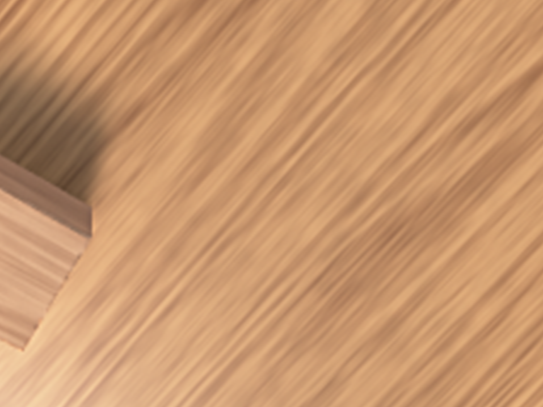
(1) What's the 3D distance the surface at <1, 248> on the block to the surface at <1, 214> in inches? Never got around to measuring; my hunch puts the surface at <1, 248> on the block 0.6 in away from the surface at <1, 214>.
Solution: 0.4 in
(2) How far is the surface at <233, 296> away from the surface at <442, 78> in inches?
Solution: 3.5 in
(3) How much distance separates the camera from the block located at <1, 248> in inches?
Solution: 10 in
